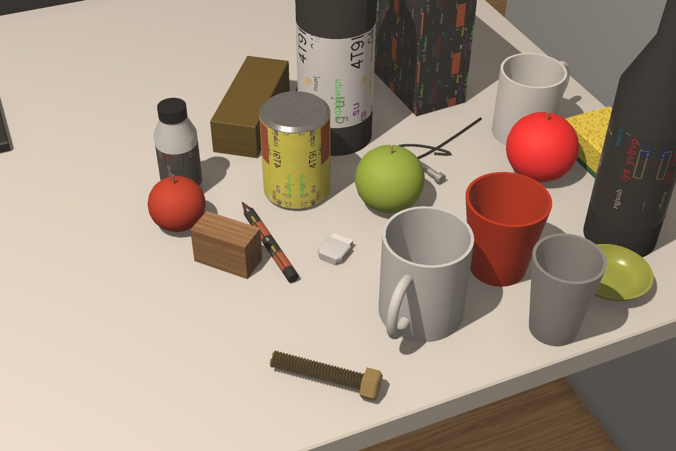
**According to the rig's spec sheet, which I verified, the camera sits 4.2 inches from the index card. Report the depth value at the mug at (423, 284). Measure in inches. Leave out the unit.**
32.4

